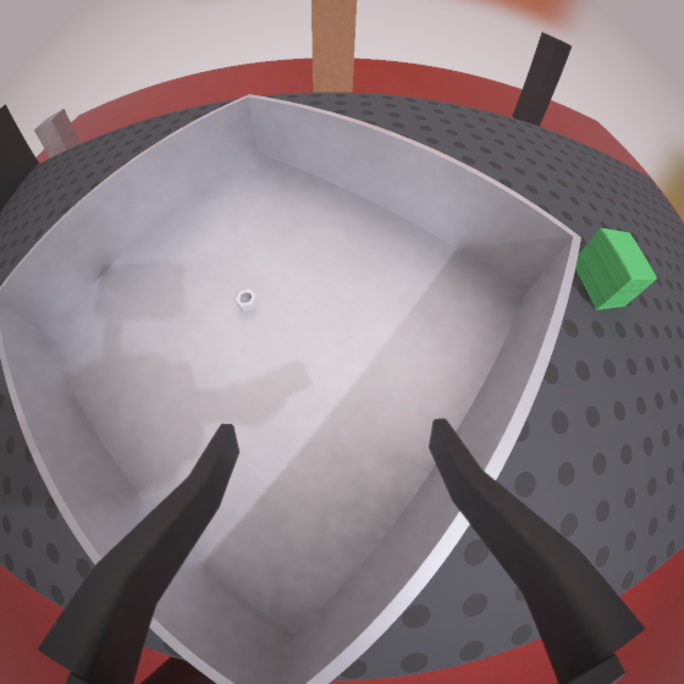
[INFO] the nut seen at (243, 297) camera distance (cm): 20.6
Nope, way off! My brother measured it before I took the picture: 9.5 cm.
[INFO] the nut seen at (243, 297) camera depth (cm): 9.5
